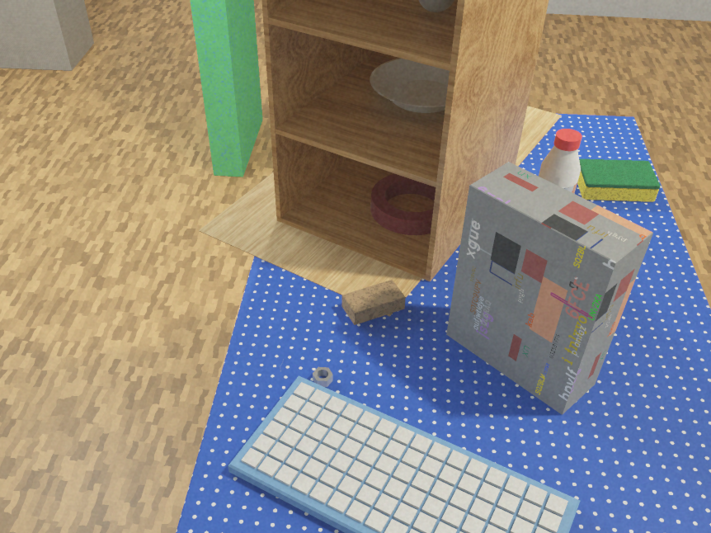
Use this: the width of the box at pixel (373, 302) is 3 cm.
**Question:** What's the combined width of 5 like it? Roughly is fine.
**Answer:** 15 cm

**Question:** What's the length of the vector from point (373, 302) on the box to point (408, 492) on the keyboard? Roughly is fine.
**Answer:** roughly 19 cm

